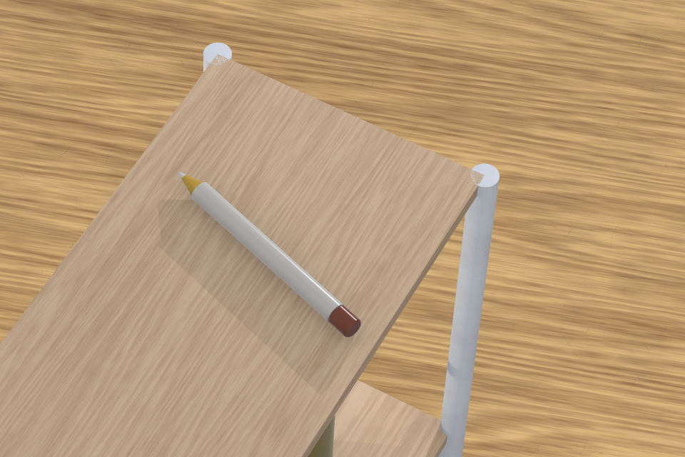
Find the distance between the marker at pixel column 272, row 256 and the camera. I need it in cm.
156 cm
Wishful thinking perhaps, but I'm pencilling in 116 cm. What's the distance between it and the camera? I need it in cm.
156 cm
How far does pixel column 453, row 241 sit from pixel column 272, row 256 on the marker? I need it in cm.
167 cm
